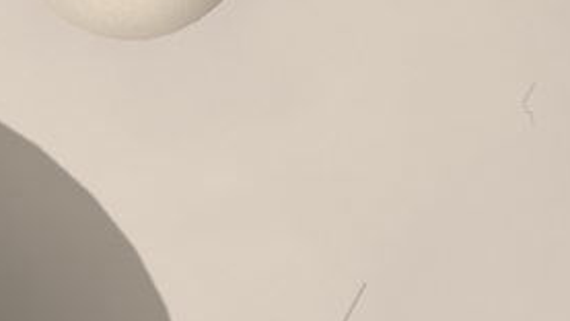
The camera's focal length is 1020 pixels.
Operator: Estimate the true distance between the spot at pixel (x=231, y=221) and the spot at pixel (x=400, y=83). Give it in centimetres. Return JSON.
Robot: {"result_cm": 4.3}
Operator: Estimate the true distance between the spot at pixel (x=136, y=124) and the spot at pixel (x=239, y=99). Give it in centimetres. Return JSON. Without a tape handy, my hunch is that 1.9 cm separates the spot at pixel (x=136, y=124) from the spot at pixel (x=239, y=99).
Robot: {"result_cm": 2.1}
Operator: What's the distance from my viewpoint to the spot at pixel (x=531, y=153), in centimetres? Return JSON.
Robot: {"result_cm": 20.8}
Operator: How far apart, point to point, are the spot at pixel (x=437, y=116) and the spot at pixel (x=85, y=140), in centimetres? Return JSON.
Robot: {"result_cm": 6.9}
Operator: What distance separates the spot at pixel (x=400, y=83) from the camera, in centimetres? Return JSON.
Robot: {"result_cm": 20}
